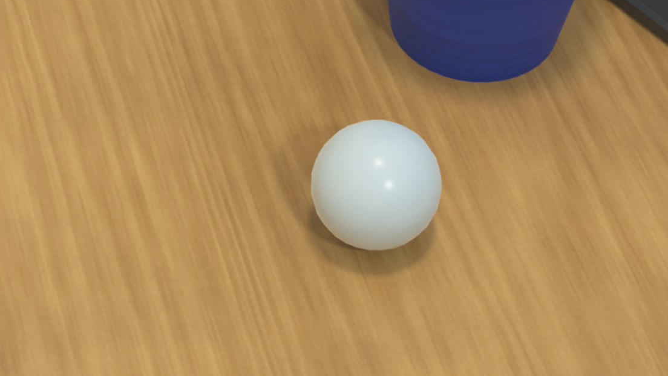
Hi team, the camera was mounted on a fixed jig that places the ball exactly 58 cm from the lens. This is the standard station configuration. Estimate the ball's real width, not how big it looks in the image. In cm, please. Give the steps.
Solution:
Depth = 58.0 cm (as stated)
Edges: (311, 184), (441, 184)
Apparent size = 441 − 311 = 130 px
Focal length ≈ 1940 px
Real size = depth × apparent size ÷ focal length = 58.0 × 130 ÷ 1940 = 3.9 cm
